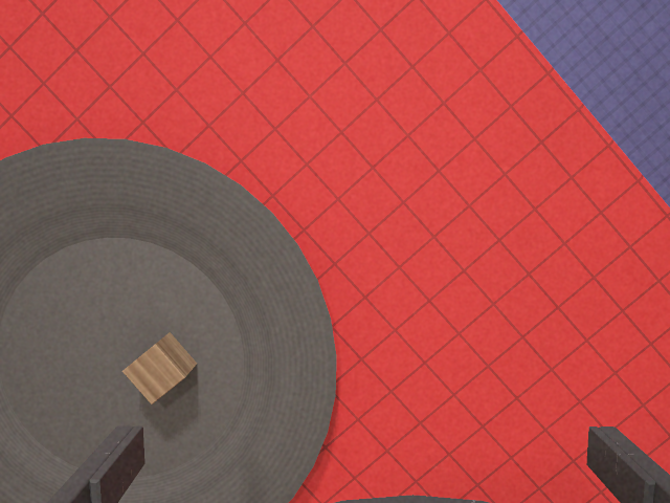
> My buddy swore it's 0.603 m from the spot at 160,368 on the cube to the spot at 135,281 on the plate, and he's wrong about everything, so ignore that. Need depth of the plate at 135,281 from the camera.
About 0.248 m.
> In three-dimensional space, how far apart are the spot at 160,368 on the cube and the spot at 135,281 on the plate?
About 0.045 m.
